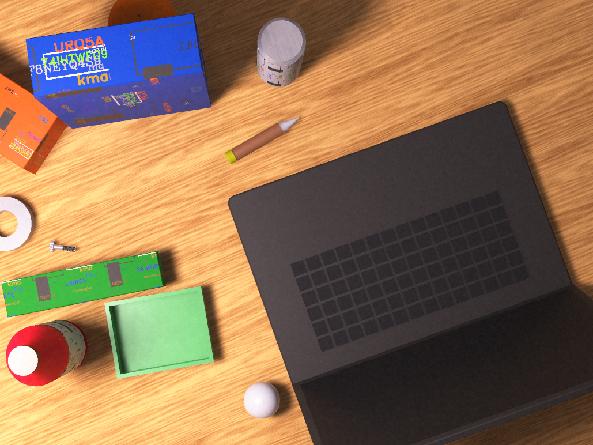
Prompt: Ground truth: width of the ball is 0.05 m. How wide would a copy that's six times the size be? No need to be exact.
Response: 0.3 m.

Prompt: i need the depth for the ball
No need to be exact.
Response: About 1.42 m.

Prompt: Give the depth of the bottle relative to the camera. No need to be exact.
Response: About 1.27 m.

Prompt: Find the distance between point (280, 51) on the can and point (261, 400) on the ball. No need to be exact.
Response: About 0.48 m.

